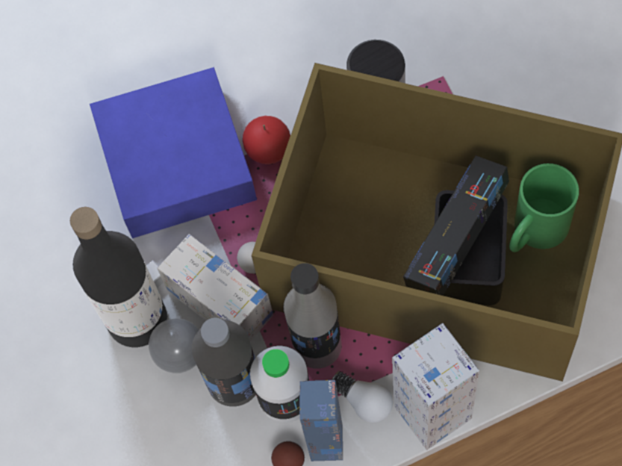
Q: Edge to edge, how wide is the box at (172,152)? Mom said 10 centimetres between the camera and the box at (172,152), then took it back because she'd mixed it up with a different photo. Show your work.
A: Distance ≈ 173.3 cm
Opposite edges: (109, 171), (235, 132)
Apparent size = sqrt((235 - 109)^2 + (171 - 132)^2) = 132 px
Focal length ≈ 1370 px
Actual size = distance * apparent size / focal length = 173.3 * 132 / 1370 = 16.7 cm
